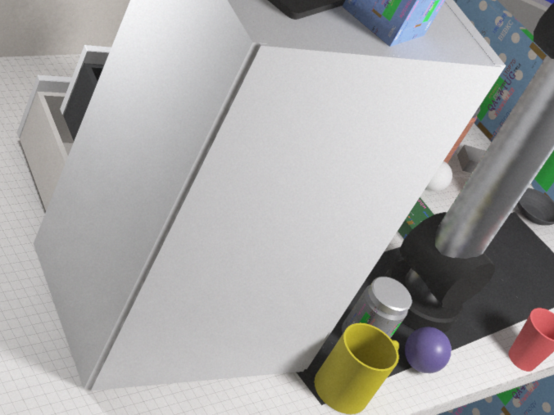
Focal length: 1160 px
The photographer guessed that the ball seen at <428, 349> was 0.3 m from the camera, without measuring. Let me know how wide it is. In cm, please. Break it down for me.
Distance from the camera ≈ 165.6 cm
Opposite edges: (405, 350), (451, 350)
Size in the image = 451 - 405 = 46 px
Real size = distance from the camera × size in the image / focal length = 165.6 × 46 / 1160 = 6.6 cm
